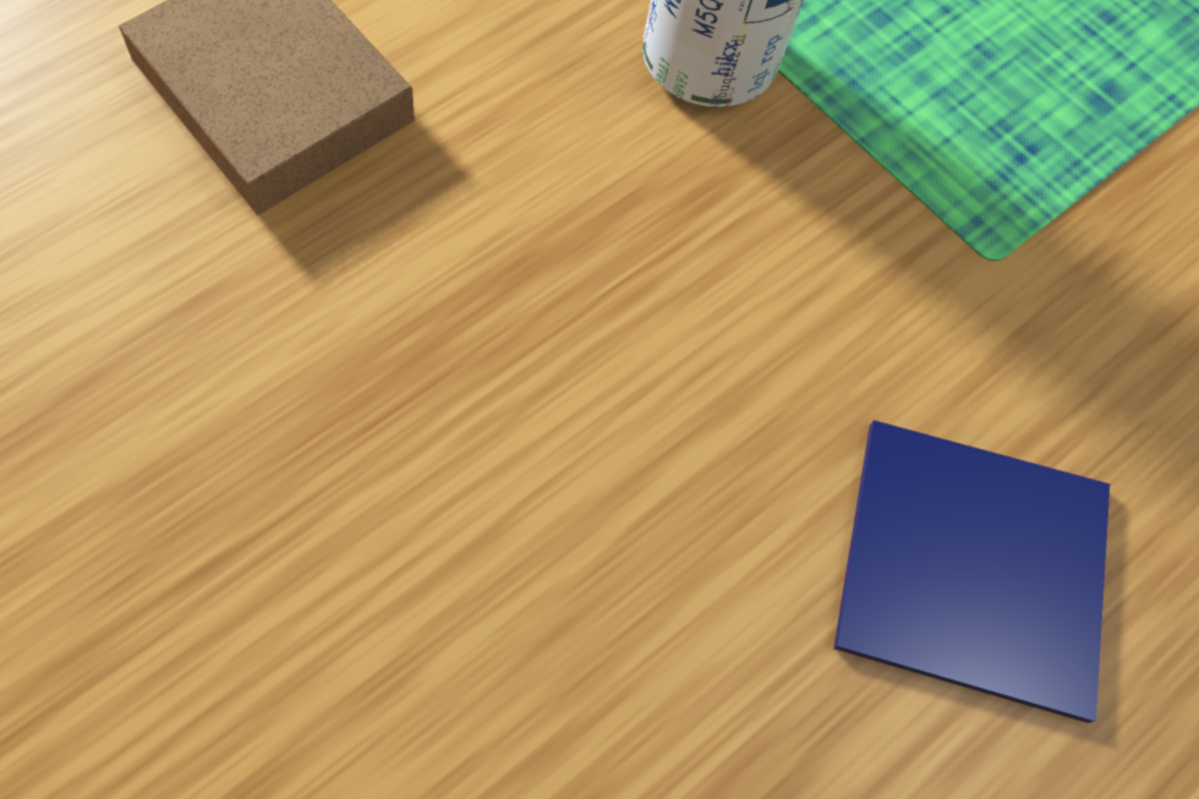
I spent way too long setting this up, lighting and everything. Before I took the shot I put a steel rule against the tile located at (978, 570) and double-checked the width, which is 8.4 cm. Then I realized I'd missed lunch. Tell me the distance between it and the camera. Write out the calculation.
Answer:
Actual span = 8.4 cm (your figure)
Endpoints: (852, 536), (1102, 604)
Span in the image = √((1102 − 852)² + (604 − 536)²) = 259 px
Focal length ≈ 1150 px
Distance from the camera = focal length × actual span / span in the image = 1150 × 8.4 / 259 = 37.3 cm
